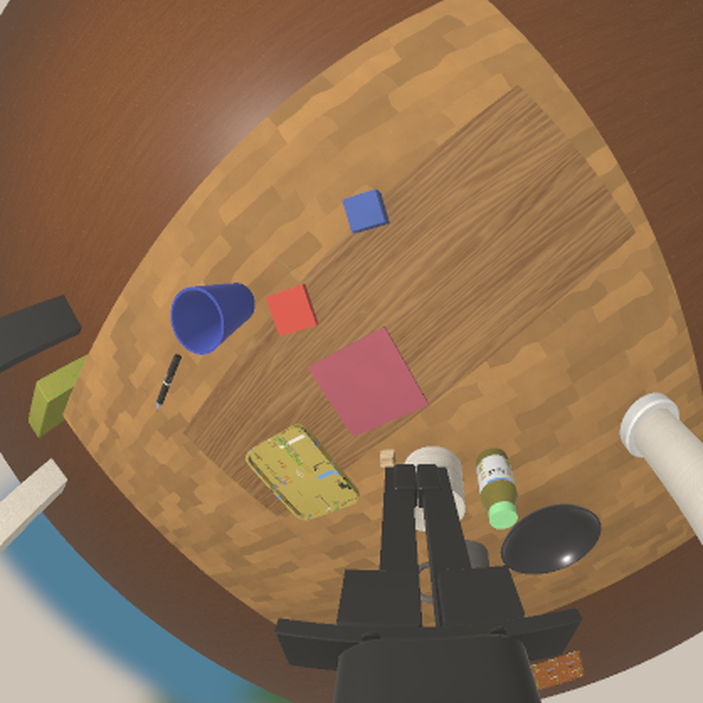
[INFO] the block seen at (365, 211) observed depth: 305 mm
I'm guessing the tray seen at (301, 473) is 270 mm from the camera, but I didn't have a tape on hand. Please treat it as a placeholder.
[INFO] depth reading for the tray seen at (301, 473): 464 mm
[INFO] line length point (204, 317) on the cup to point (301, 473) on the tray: 246 mm
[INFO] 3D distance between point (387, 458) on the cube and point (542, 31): 1277 mm
